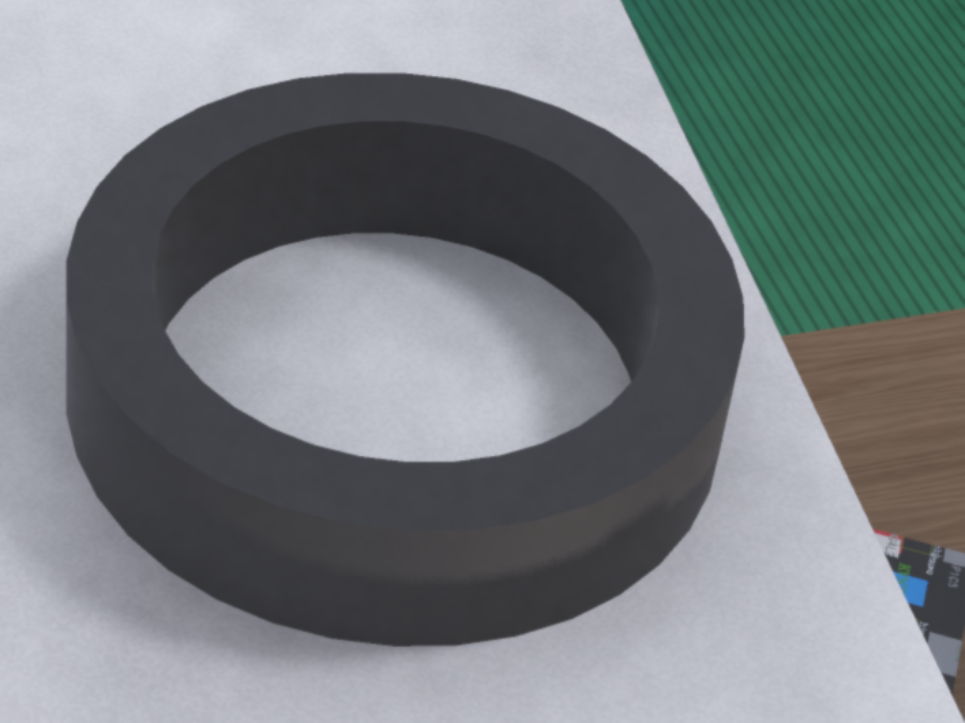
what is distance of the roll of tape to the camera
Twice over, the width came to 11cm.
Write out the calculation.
True size = 11.0 cm (from the question)
Edges: (67, 359), (739, 359)
Apparent size = 739 − 67 = 672 px
Focal length ≈ 2640 px
Depth = focal length × true size / apparent size = 2640 × 11.0 / 672 = 43.2 cm
